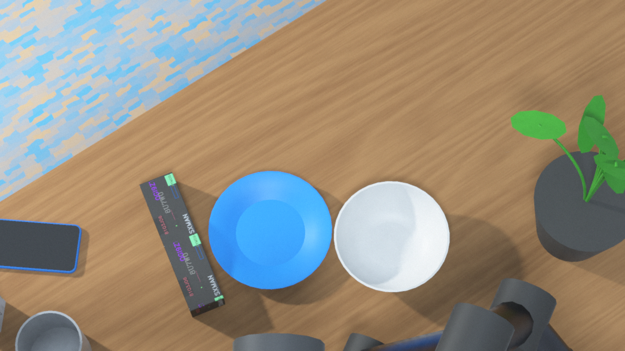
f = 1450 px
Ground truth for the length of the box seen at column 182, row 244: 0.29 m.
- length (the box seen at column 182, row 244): 0.29 m
